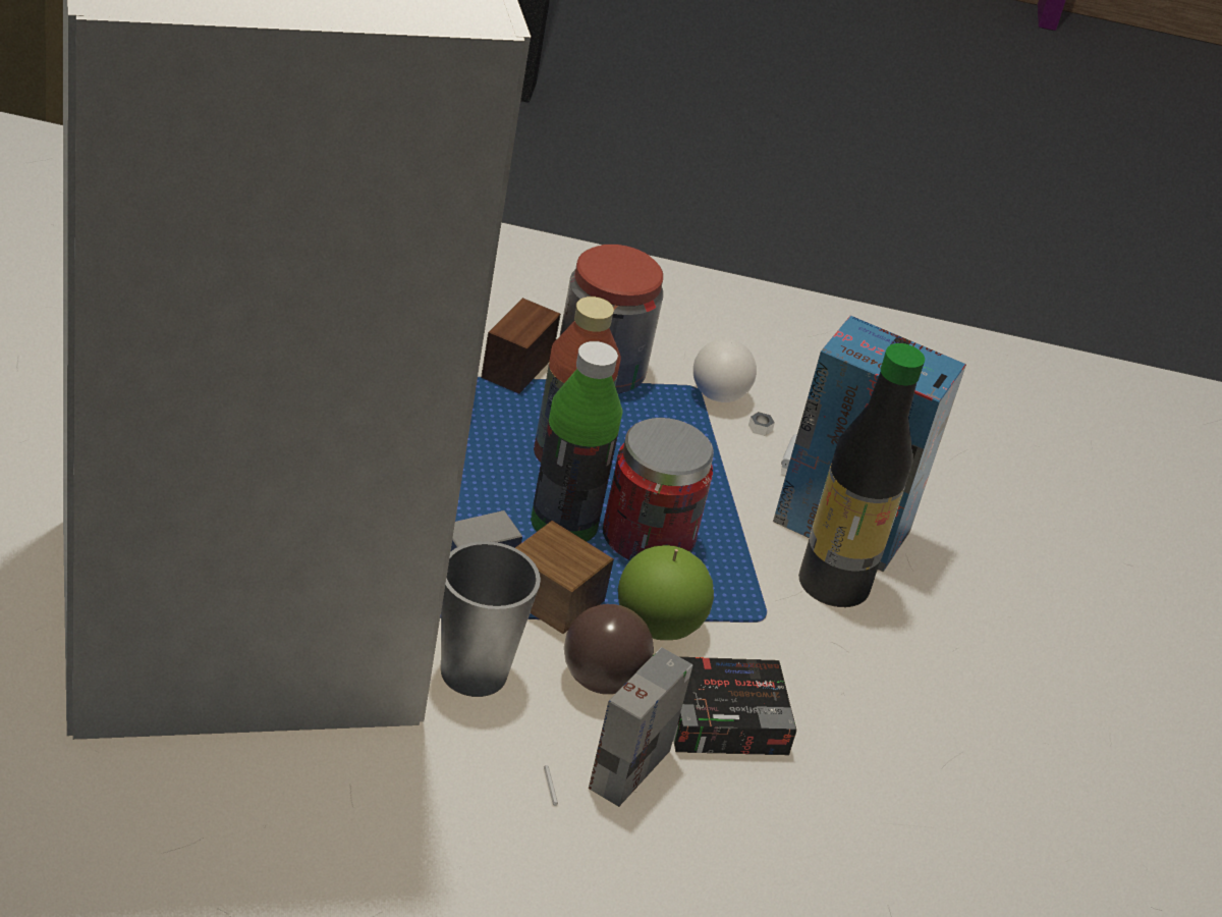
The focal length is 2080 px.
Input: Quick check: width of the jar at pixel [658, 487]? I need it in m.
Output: 0.08 m wide.
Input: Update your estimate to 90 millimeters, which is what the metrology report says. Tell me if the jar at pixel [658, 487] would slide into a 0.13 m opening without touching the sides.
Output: Yes
